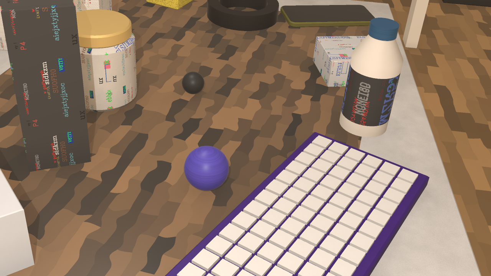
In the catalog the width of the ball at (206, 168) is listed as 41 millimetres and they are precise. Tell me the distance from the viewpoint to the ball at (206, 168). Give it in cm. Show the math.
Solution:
Physical size ≈ 4.1 cm, as given
Edge pixels: (184, 168), (228, 168)
Size in the image = 228 - 184 = 44 px
Focal length ≈ 590 px
Depth = focal length × physical size / size in the image = 590 × 4.1 / 44 = 55.0 cm
